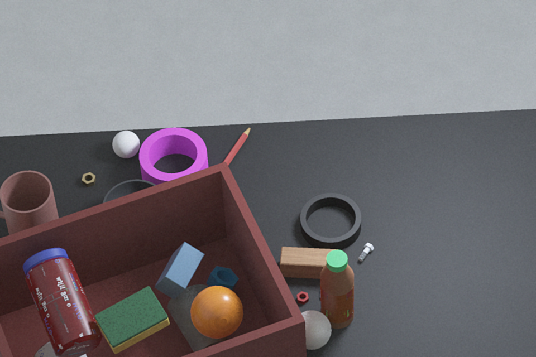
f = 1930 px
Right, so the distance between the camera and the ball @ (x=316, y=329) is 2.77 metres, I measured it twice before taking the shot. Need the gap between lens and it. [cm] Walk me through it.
Distance ≈ 277.0 cm (given)
Answer: 277.0 cm
